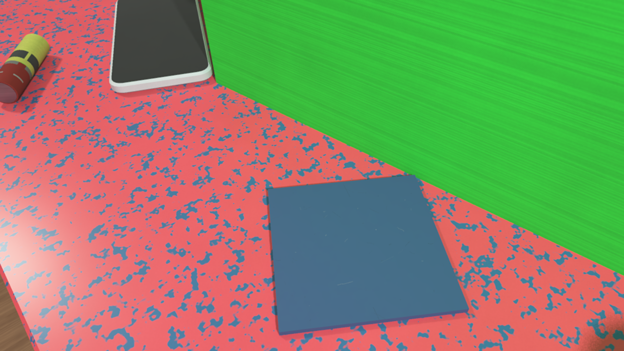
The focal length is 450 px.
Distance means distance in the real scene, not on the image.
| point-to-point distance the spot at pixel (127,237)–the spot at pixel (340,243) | 11 centimetres. |
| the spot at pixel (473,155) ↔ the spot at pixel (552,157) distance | 4 centimetres. |
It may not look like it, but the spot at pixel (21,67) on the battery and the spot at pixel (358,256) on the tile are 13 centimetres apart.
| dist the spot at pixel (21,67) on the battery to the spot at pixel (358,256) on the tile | 13 centimetres. |
